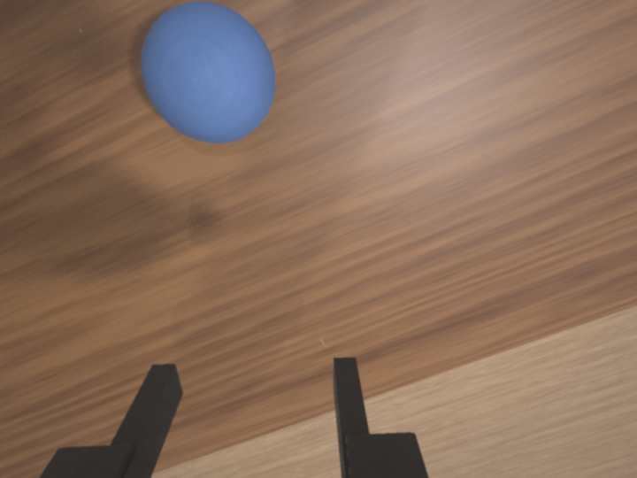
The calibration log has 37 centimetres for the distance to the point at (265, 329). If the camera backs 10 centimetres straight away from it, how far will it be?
That comes to 47 centimetres.

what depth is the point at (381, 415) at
The camera depth at the point at (381, 415) is 178.3 centimetres.

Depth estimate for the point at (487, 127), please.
Relative to the camera, the point at (487, 127) sits at a depth of 28.9 centimetres.

